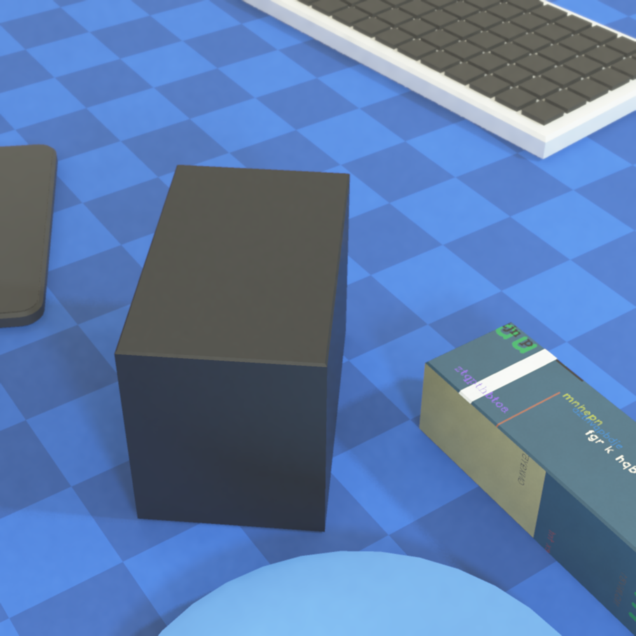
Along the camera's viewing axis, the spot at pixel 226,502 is 16.4 in out.
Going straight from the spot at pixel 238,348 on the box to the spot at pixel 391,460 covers 4 in.
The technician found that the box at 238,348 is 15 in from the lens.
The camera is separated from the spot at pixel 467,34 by 27.6 in.
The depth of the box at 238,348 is 15 in.
